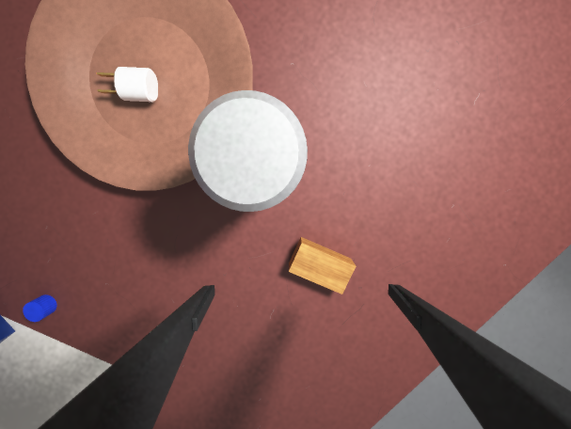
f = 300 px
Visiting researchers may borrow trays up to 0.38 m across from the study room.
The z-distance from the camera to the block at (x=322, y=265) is 0.254 m.
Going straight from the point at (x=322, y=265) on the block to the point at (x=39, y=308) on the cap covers 0.254 m.
